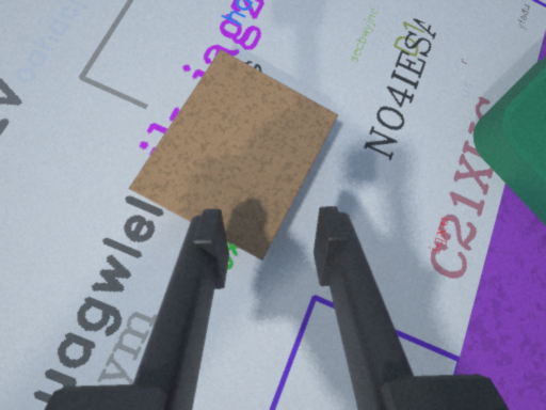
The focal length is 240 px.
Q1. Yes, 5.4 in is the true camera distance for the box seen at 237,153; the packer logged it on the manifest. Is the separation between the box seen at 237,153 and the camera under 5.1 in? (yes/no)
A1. no

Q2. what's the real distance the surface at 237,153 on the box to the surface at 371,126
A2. 4.2 in

